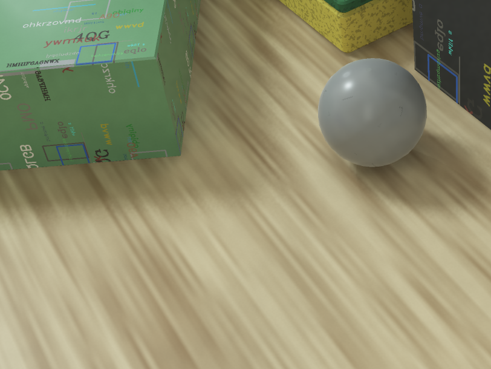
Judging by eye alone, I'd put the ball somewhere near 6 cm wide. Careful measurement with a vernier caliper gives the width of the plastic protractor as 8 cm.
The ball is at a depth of 36 cm.
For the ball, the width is 4 cm.
